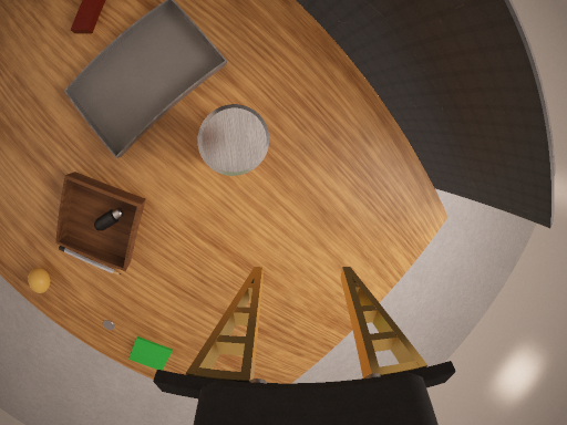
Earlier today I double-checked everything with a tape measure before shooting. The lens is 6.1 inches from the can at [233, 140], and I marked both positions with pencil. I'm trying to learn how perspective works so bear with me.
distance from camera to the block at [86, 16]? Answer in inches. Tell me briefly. Depth: 5.5 inches.
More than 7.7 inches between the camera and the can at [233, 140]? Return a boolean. False
